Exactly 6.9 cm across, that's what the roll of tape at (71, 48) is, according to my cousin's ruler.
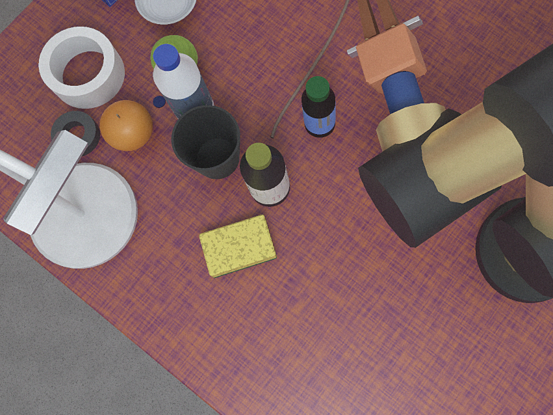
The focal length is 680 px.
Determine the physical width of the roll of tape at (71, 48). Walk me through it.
True span ≈ 6.9 cm (from the question)
There's nothing to calculate: the width is 6.9 cm.
